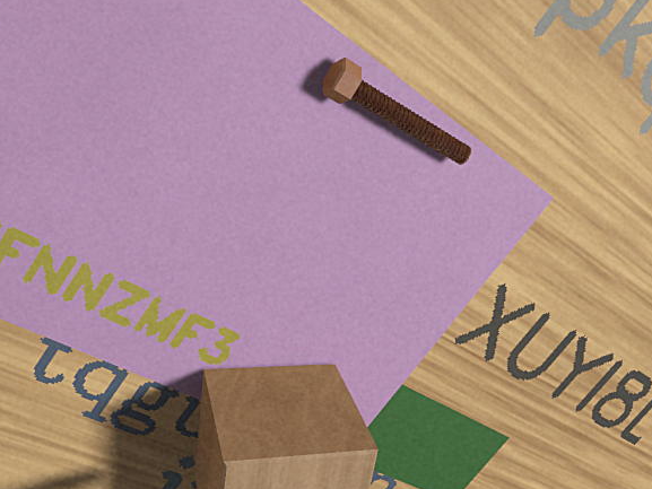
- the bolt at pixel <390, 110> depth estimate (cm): 12.1
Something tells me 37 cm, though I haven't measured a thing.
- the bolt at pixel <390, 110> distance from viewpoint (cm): 12.1
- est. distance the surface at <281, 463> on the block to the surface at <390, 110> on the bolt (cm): 6.4
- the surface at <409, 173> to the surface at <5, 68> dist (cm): 7.2
